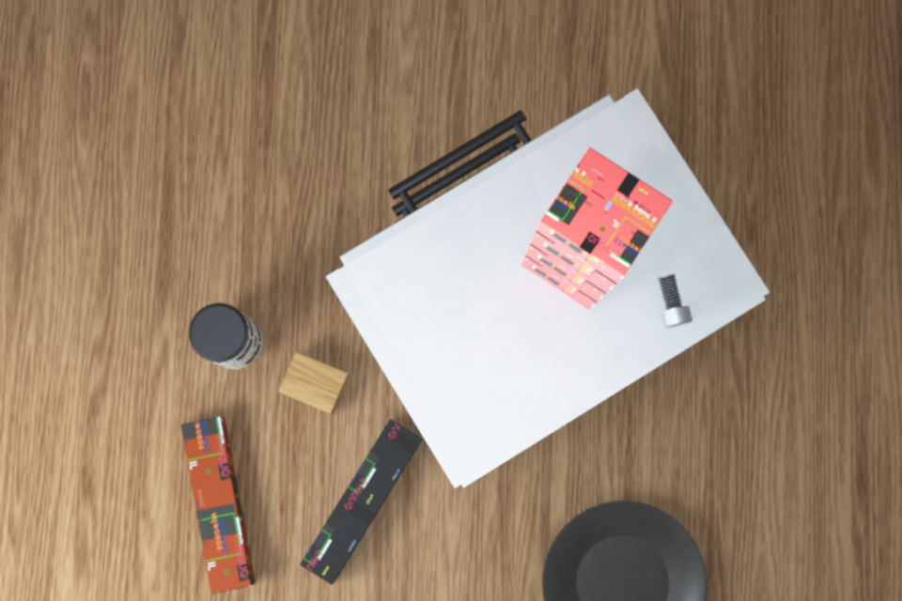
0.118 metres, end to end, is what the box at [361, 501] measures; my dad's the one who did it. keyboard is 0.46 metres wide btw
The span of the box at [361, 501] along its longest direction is 0.118 metres.
